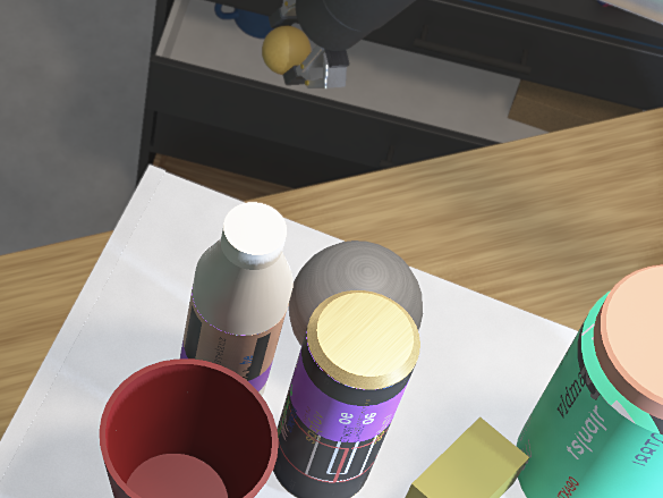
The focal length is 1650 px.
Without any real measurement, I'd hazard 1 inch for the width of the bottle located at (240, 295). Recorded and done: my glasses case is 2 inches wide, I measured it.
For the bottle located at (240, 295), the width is 1.9 inches.
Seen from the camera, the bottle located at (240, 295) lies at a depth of 31.2 inches.
